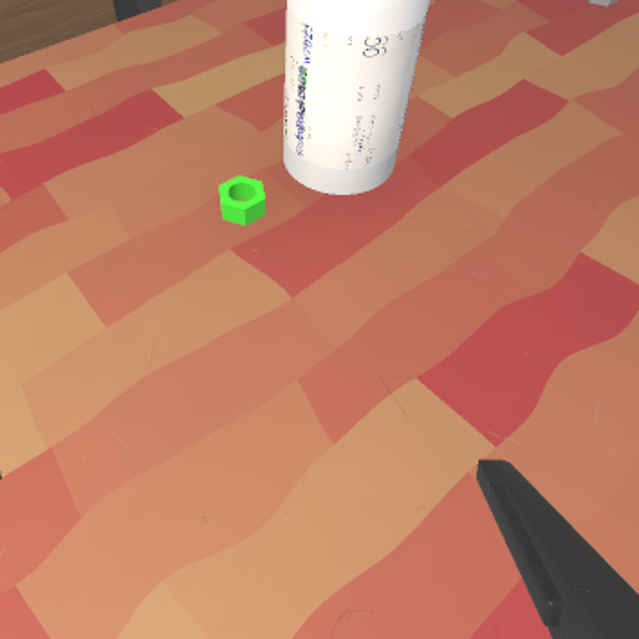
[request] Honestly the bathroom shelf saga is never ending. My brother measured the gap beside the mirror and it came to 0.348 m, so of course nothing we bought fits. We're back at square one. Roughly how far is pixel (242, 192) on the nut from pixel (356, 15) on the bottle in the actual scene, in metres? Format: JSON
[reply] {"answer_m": 0.09}
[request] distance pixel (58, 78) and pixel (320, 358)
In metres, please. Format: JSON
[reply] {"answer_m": 0.23}
